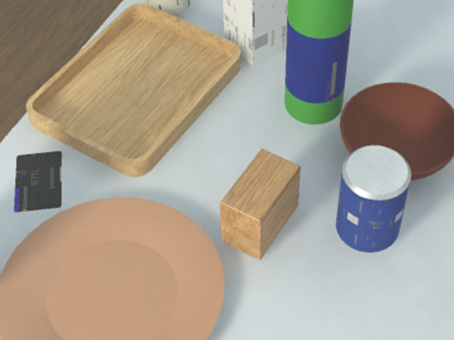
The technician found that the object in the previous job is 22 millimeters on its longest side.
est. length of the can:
124 millimeters
